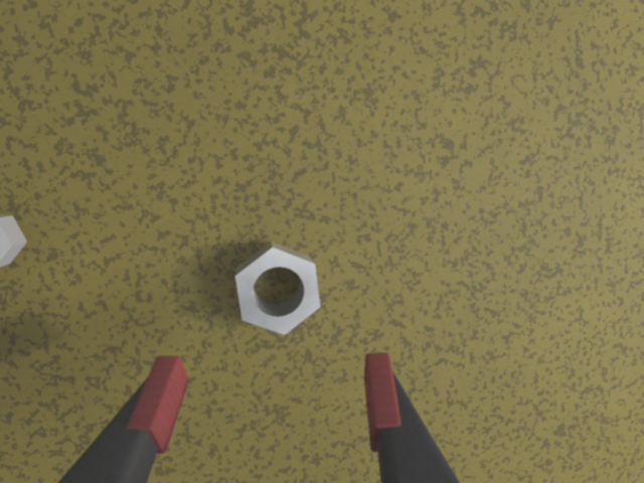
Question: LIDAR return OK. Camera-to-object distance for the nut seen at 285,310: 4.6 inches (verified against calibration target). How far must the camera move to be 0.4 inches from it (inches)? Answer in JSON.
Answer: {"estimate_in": 4.2}

